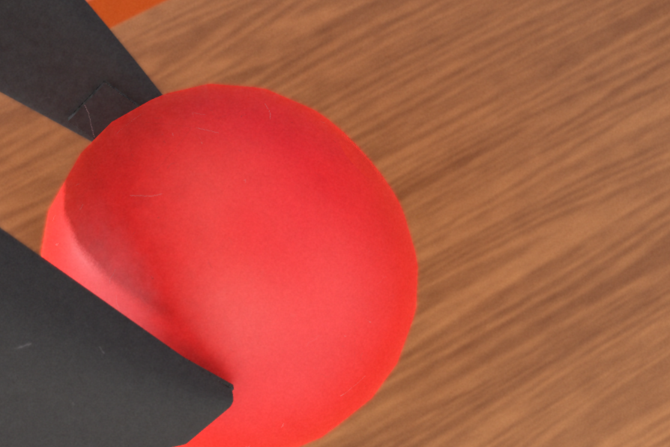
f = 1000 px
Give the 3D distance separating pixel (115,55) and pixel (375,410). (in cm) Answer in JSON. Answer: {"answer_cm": 85.5}
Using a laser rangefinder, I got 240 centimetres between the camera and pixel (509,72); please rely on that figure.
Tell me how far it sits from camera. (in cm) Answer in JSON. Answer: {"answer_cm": 240}
